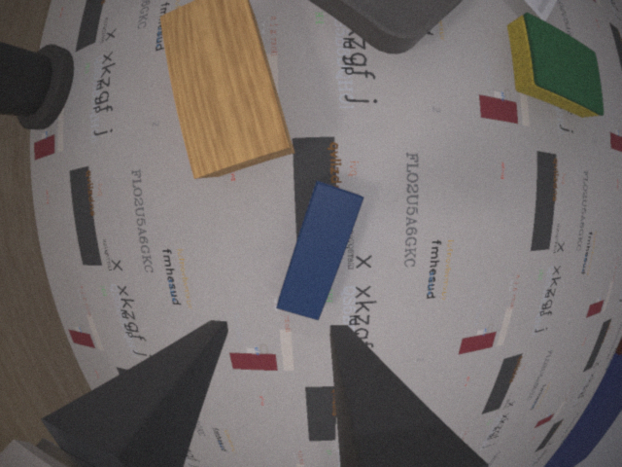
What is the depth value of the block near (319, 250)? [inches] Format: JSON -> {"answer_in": 7.2}
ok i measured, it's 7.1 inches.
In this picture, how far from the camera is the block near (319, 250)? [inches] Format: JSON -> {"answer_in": 7.1}
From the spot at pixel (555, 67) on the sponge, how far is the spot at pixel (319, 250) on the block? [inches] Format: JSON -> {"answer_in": 9.7}
